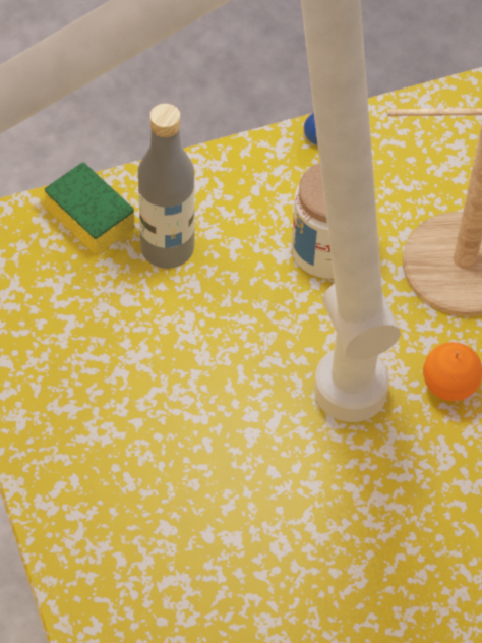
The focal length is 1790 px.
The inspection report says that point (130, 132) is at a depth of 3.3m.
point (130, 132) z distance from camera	3.3m
